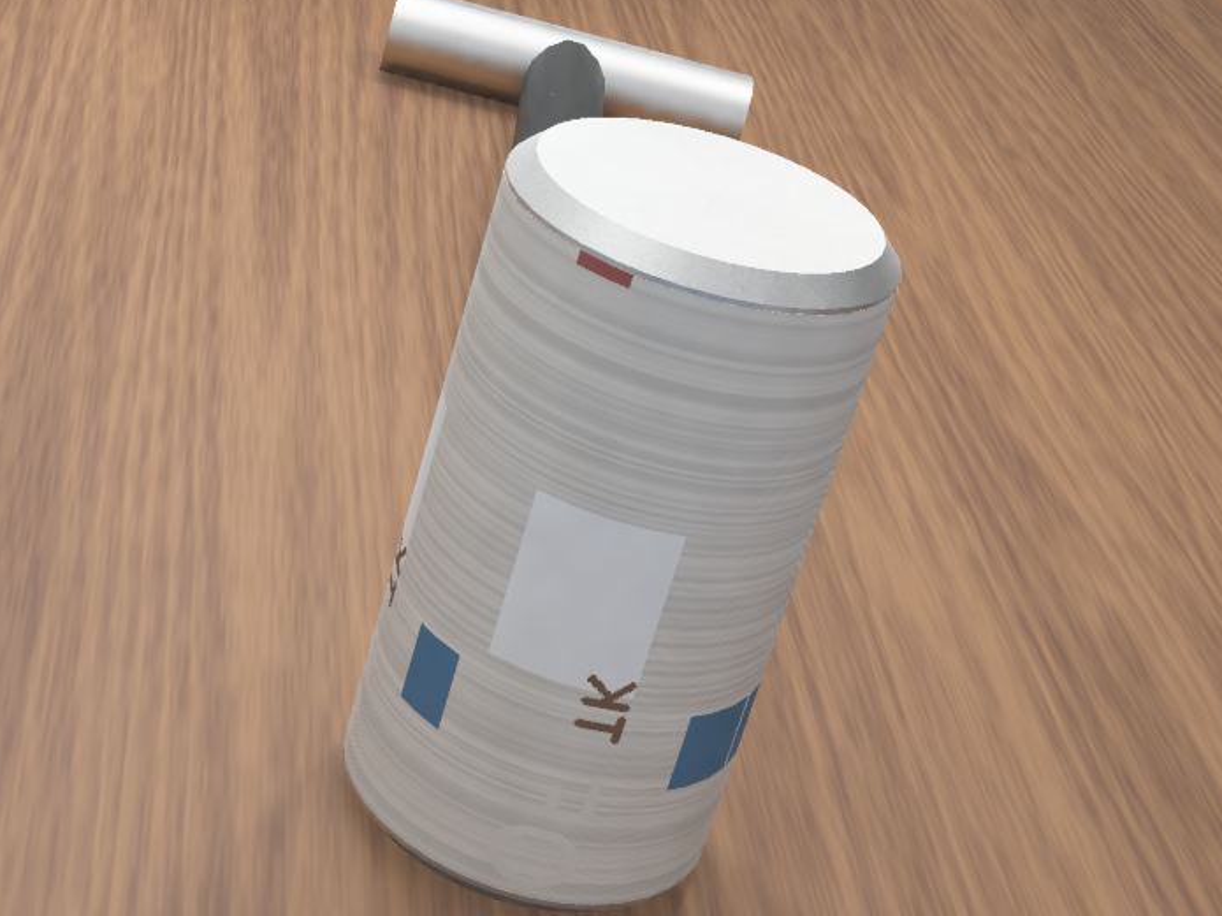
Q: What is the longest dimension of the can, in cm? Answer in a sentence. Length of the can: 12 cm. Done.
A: The span of the can along its longest direction is 12 cm.
